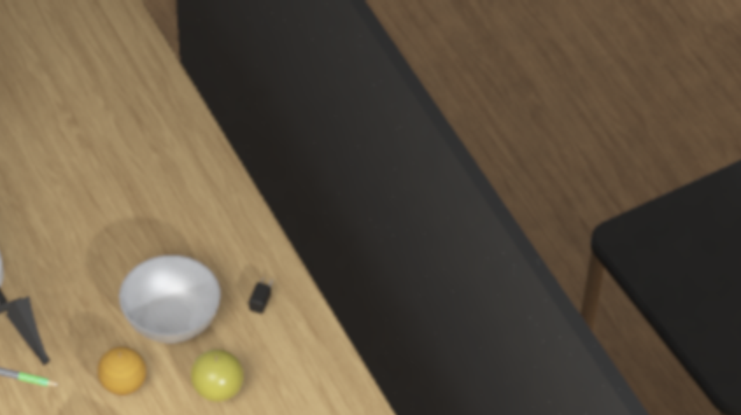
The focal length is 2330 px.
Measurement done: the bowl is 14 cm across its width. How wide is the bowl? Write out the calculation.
Actual span ≈ 14.0 cm (from the question)
No estimate is needed, so the answer is 14.0 cm.
